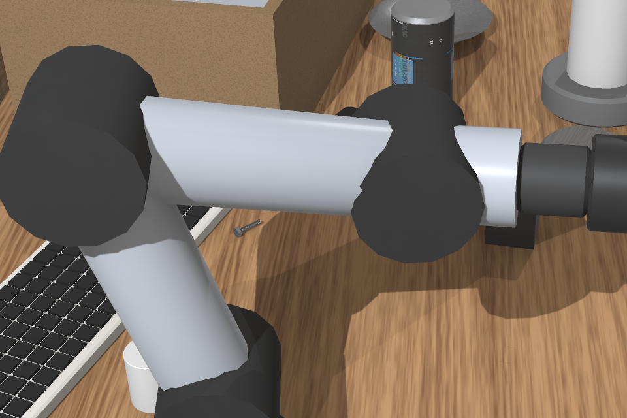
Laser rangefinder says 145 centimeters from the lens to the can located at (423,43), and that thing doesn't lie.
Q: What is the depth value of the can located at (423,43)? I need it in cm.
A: 145 centimeters
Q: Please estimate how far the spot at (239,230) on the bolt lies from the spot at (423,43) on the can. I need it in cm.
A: Around 33.4 centimeters
